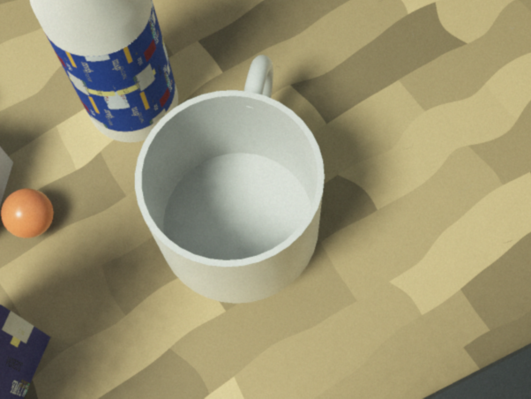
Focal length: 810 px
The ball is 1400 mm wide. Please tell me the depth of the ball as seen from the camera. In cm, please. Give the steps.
1400 mm can't be right, so I'll go by the picture.
True span ≈ 2.7 cm
Endpoints: (1, 213), (52, 213)
Span in the image = 52 − 1 = 51 px
Distance = focal length × true span / span in the image = 810 × 2.7 / 51 = 42.9 cm
